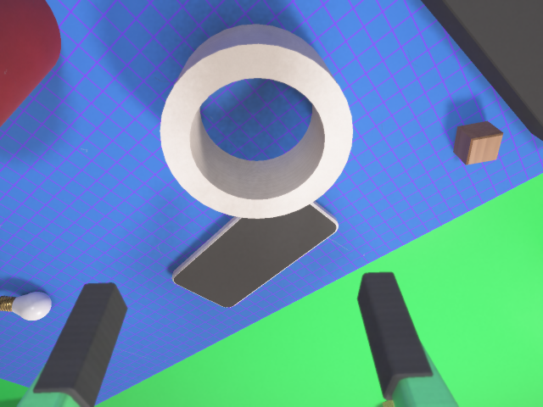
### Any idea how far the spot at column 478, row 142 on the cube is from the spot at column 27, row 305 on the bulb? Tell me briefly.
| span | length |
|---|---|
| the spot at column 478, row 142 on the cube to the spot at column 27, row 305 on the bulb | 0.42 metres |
Straight line: 0.42 metres.

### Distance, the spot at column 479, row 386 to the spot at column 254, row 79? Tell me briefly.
Straight line: 2.666 metres.

